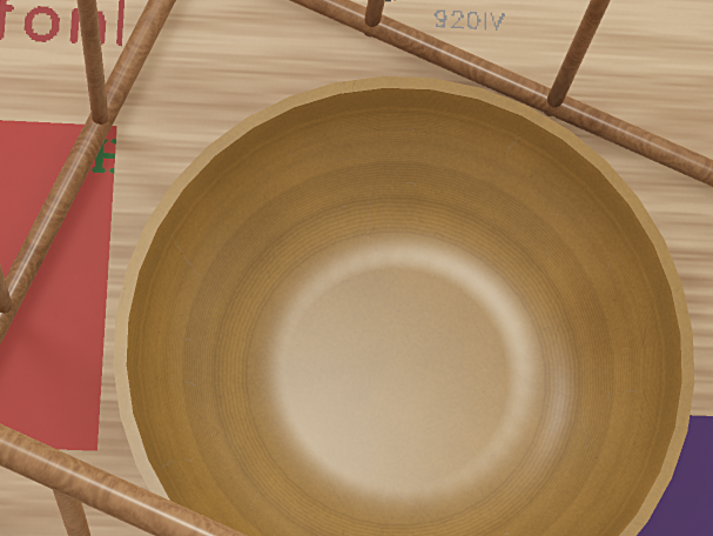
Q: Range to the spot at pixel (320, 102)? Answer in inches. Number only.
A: 20.6
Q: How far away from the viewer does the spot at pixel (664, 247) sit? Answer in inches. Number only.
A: 20.4
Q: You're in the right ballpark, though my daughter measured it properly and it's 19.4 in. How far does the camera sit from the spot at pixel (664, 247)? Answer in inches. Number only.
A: 19.4
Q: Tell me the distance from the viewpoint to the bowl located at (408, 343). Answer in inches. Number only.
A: 20
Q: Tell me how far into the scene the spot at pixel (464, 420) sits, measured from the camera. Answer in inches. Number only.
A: 19.9
